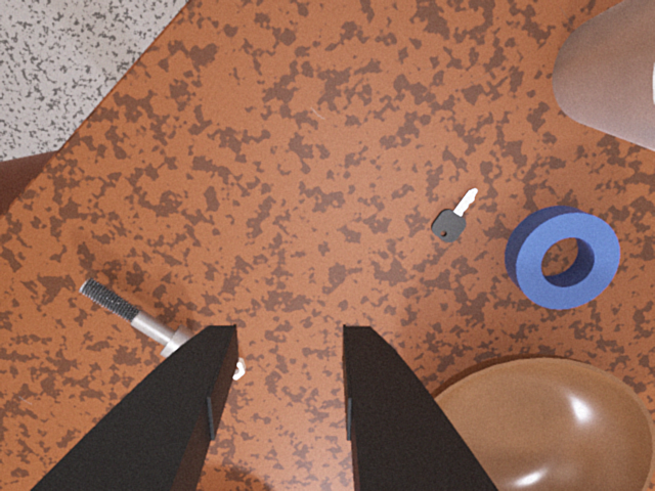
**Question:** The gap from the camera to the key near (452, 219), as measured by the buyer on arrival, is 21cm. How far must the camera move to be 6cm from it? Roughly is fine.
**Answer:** 15cm

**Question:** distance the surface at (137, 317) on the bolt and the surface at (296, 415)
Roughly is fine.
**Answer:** 10cm

